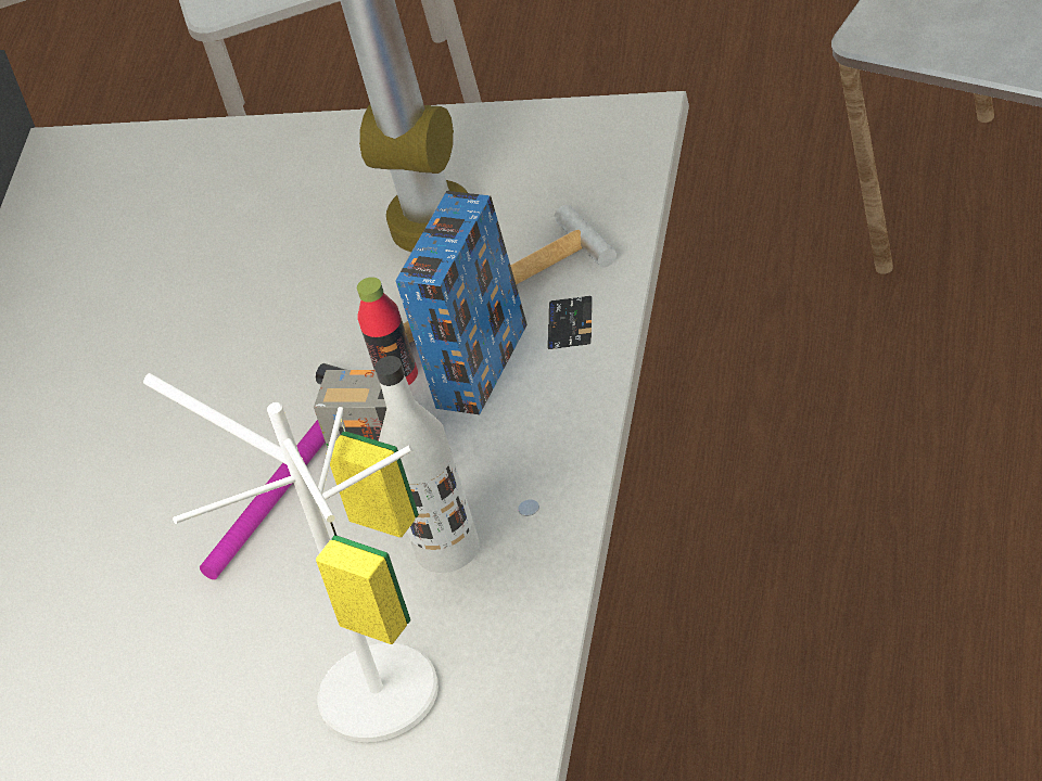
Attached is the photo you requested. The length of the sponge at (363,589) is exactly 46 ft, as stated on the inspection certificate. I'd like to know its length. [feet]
Roughly 0.4 ft. The 46 ft figure must have the wrong number or unit.

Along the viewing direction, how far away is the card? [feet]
13.6 ft

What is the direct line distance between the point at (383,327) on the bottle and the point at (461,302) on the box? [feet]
0.4 ft

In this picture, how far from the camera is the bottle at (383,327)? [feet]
13.3 ft

